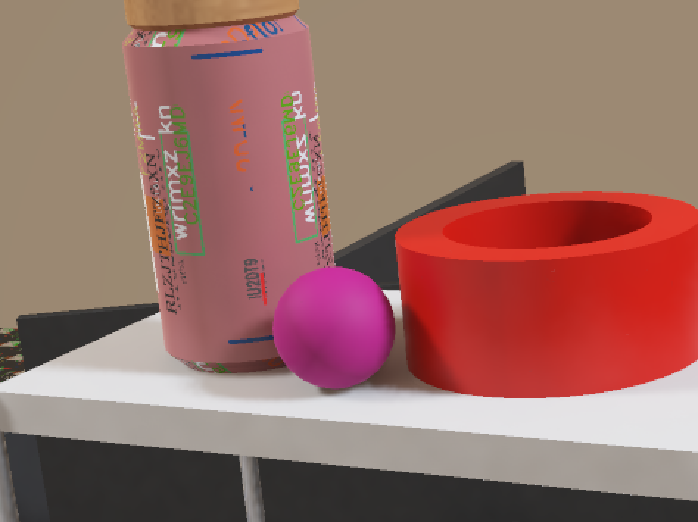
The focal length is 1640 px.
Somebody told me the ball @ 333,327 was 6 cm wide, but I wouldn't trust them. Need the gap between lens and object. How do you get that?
Real size ≈ 4.1 cm
Opposite edges: (291, 285), (376, 369)
Apparent size = √((376 − 291)² + (369 − 285)²) = 120 px
Depth = focal length × real size ÷ apparent size = 1640 × 4.1 ÷ 120 = 56.0 cm
